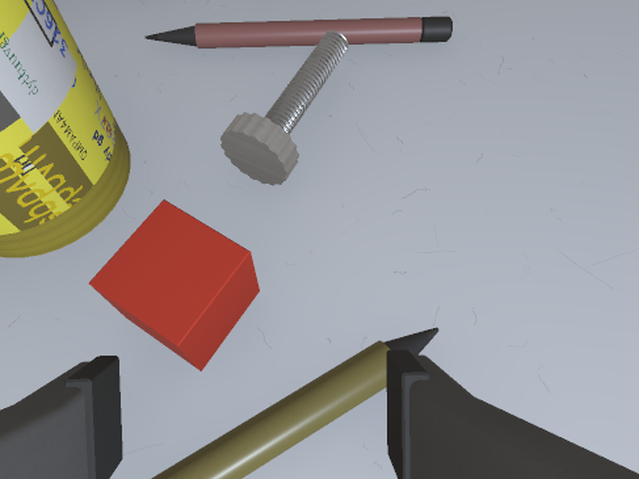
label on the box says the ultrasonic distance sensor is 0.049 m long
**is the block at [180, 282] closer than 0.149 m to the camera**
Yes

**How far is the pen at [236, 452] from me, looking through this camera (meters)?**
0.111 m

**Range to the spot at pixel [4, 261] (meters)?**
0.142 m

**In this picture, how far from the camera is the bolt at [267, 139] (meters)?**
0.137 m

